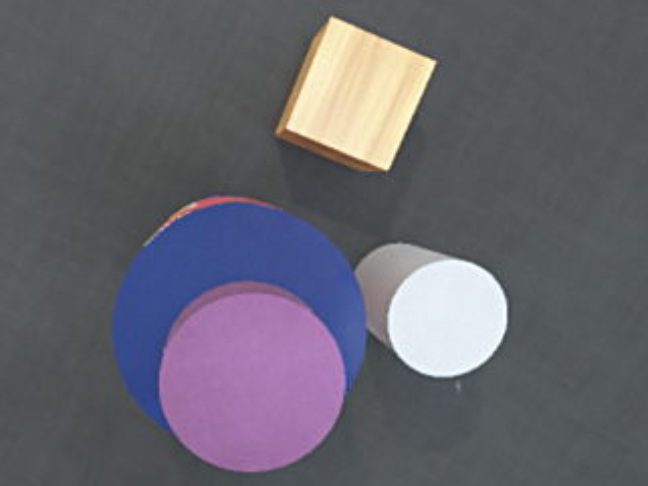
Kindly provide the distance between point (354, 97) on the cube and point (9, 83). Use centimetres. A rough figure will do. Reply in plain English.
Close to 11 cm.
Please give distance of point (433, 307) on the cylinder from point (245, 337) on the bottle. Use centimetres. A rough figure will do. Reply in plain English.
Roughly 10 cm in a straight line.
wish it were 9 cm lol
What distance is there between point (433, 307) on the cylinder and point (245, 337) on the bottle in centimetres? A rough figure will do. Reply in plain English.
Around 10 cm.
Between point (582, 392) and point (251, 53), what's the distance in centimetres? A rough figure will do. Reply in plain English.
They're about 16 cm apart.
